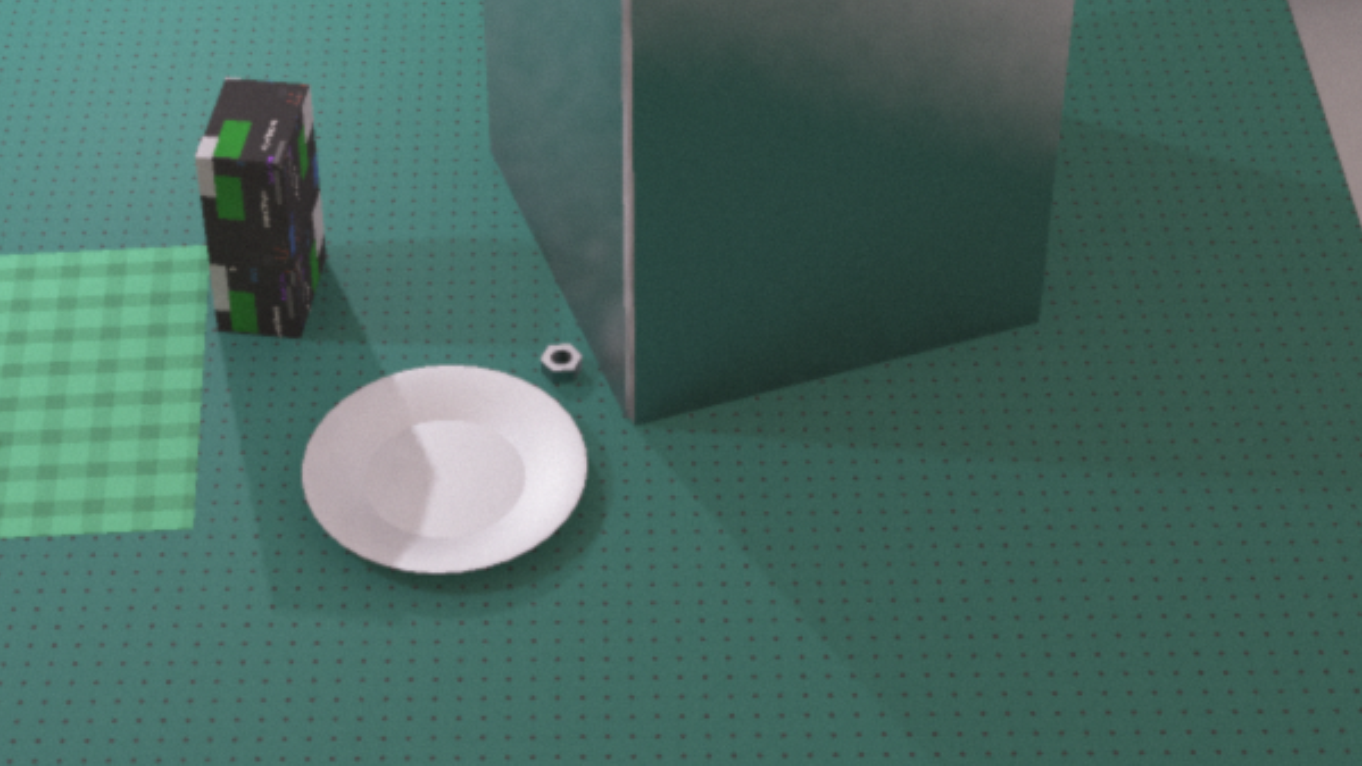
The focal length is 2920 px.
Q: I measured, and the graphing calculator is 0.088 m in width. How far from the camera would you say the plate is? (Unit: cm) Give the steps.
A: Physical span ≈ 19.4 cm
Endpoints: (303, 469), (585, 469)
Span in pixels = 585 − 303 = 282 px
Depth = focal length × physical span / span in pixels = 2920 × 19.4 / 282 = 200.9 cm
